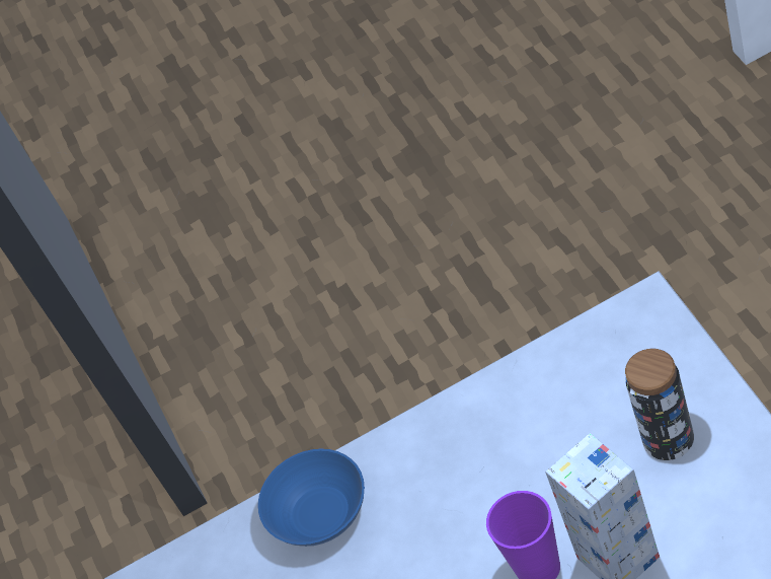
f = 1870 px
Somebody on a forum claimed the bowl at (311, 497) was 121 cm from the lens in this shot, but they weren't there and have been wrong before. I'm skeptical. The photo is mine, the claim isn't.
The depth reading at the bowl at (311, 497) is 223 cm.
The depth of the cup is 209 cm.
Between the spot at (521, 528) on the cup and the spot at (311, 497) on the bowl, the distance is 29 cm.
